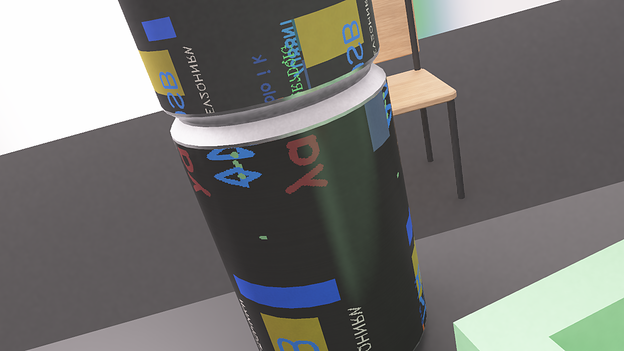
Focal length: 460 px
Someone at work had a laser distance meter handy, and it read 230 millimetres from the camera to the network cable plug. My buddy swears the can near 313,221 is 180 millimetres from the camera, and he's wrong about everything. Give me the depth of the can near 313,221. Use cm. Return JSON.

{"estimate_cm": 13.6}

